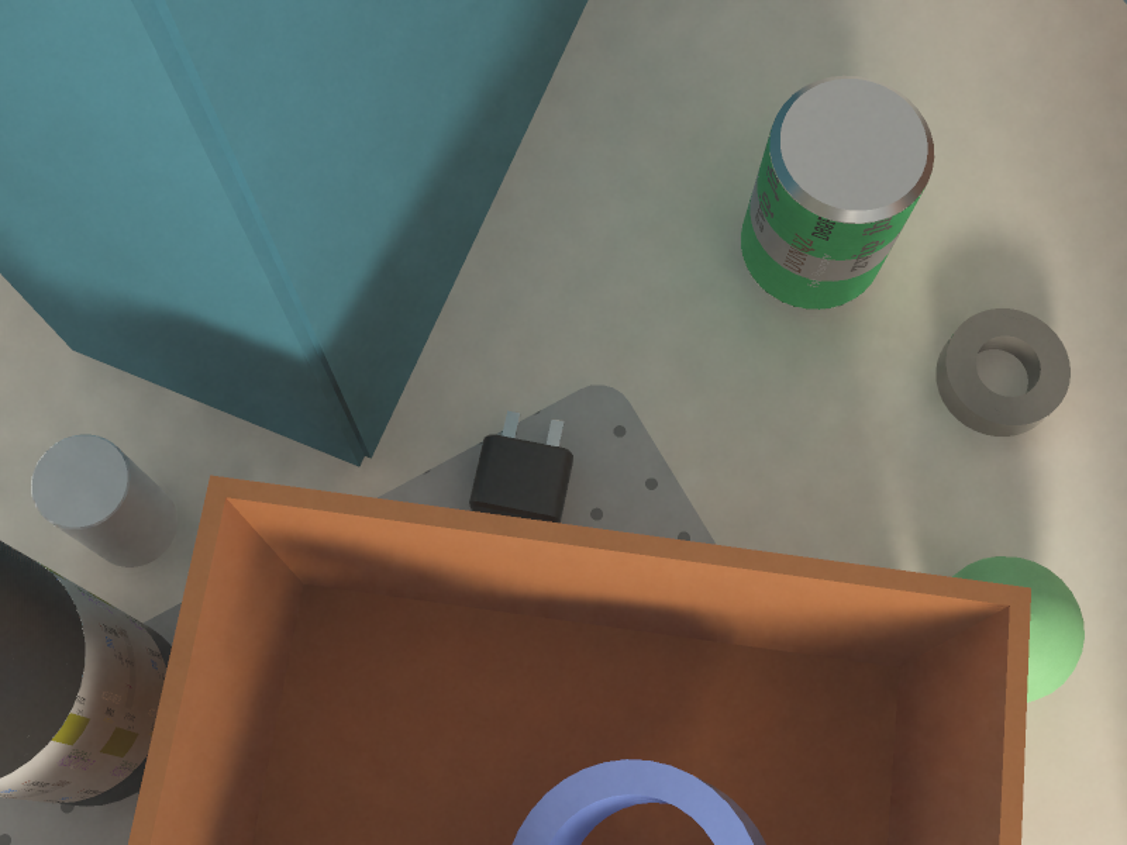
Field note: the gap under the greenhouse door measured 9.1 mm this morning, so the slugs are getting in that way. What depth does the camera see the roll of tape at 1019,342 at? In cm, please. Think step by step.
Physical span ≈ 6.5 cm
Edges: (956, 418), (1048, 327)
Span in pixels = √((1048 - 956)² + (418 - 327)²) = 129 px
Focal length ≈ 1400 px
Depth = focal length × physical span / span in pixels = 1400 × 6.5 / 129 = 70.5 cm
